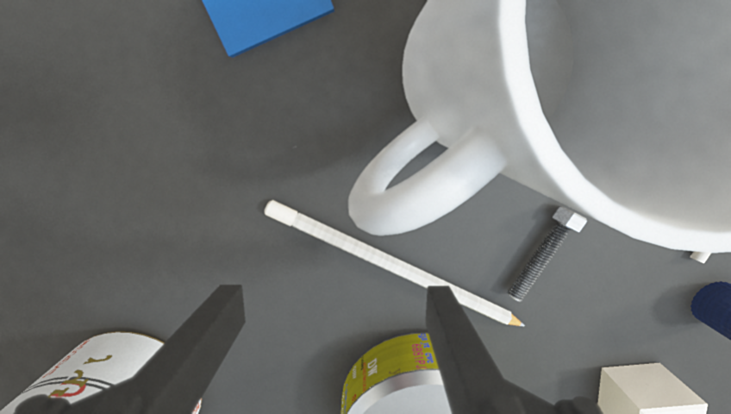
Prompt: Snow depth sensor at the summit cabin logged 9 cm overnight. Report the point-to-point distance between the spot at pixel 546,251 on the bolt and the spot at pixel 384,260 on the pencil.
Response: 7.6 cm

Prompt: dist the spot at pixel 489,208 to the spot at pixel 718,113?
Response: 9.1 cm

